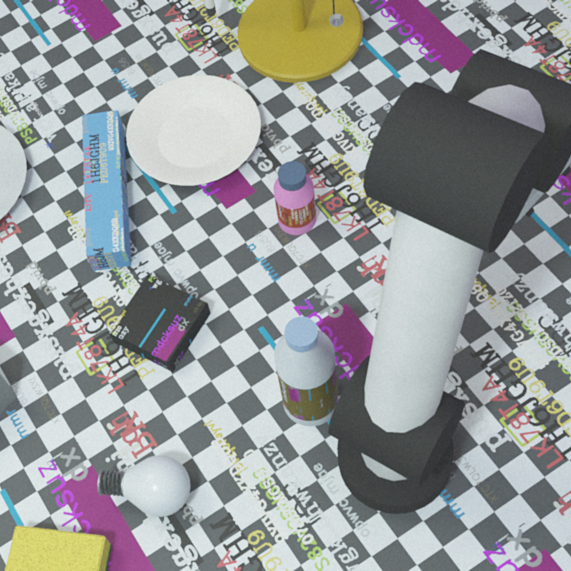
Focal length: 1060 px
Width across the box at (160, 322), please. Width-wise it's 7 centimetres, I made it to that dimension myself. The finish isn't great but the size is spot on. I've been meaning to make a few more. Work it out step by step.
Physical span = 7.0 cm (given)
So the width is 7.0 cm.
